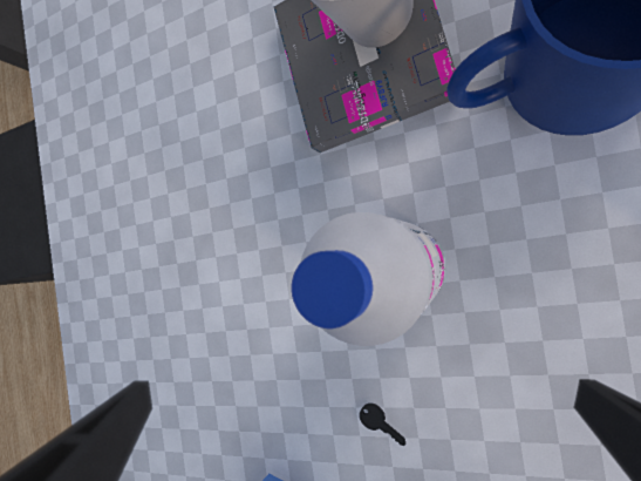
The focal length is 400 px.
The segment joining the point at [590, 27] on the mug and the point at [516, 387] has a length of 0.231 m.
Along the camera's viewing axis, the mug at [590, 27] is 0.256 m out.
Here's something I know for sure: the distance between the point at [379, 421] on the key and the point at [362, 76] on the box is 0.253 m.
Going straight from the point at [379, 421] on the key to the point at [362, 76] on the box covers 0.253 m.
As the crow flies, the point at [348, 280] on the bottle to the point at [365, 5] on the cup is 0.16 m.
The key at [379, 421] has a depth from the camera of 0.301 m.
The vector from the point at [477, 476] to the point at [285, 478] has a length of 0.153 m.
